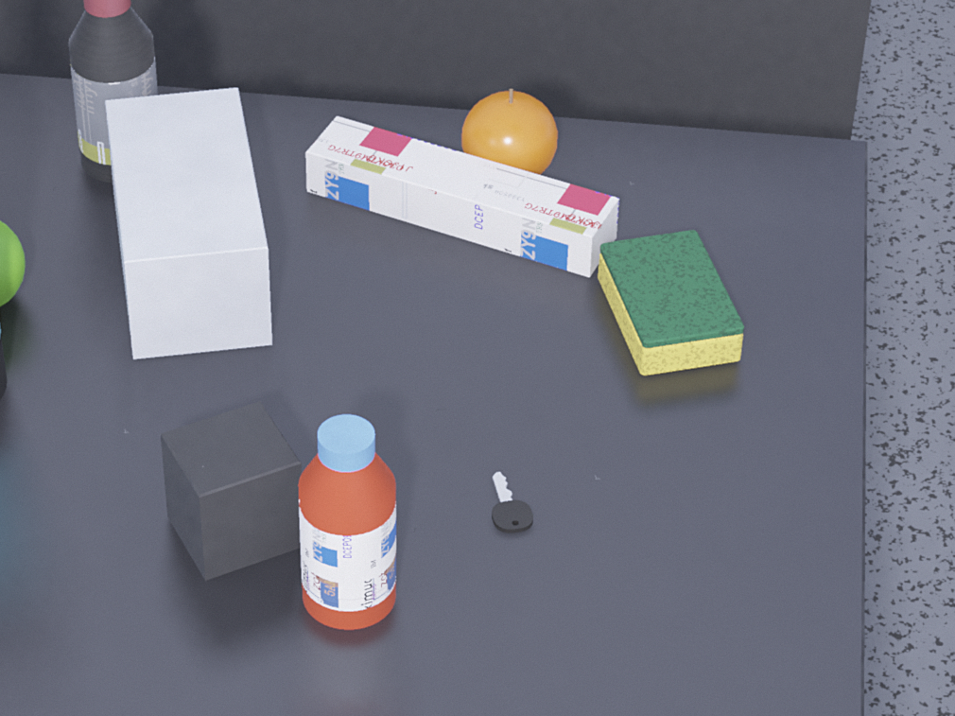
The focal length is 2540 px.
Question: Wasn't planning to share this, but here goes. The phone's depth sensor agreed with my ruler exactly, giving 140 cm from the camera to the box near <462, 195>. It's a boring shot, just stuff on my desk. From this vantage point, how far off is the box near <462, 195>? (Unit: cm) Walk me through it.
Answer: Depth = 140.0 cm (as stated)
Answer: 140.0 cm
